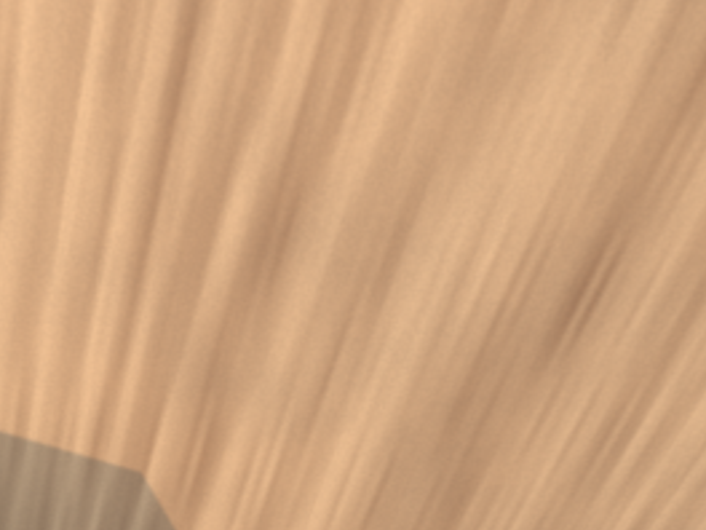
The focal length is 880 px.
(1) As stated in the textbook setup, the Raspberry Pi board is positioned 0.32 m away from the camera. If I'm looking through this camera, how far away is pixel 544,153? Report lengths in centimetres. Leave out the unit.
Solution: 14.6
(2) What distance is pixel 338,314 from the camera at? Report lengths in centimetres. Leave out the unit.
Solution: 15.2
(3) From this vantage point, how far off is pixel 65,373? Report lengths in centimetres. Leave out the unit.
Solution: 14.8
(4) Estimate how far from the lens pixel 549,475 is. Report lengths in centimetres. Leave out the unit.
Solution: 17.3
